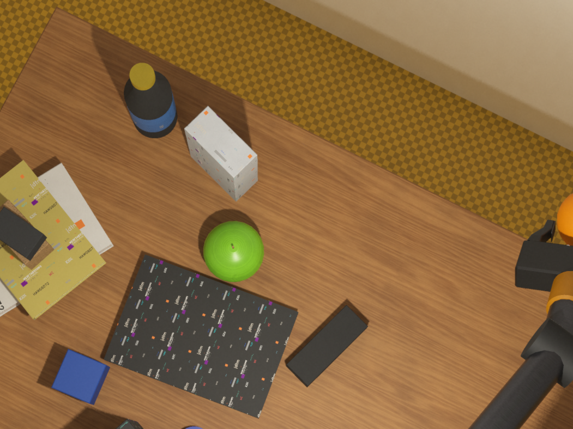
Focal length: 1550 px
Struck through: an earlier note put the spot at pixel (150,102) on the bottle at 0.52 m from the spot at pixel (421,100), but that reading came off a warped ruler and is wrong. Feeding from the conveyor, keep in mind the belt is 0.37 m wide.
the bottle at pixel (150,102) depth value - 1.91 m
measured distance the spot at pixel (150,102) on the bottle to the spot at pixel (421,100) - 1.01 m
